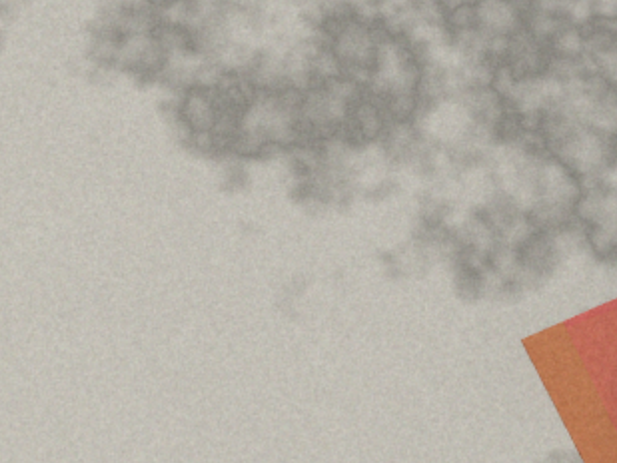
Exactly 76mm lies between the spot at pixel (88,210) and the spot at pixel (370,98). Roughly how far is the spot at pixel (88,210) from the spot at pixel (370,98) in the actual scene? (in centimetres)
7.6 cm

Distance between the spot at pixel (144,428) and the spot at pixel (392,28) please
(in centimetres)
approximately 12.3 cm

